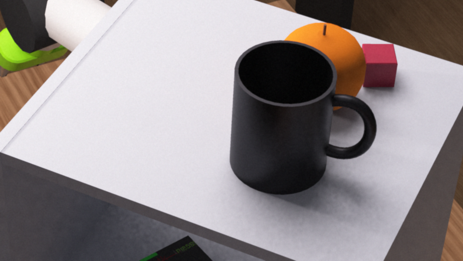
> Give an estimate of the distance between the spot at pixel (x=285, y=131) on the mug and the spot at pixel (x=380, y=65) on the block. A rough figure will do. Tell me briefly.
0.17 meters or so.
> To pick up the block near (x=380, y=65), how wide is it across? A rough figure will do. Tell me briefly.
Looks like 0.03 meters.
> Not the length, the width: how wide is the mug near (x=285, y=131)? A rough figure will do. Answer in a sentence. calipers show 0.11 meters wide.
The stated value is 0.11 meters.
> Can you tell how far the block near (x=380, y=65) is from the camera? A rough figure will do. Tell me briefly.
1.15 meters from the camera.
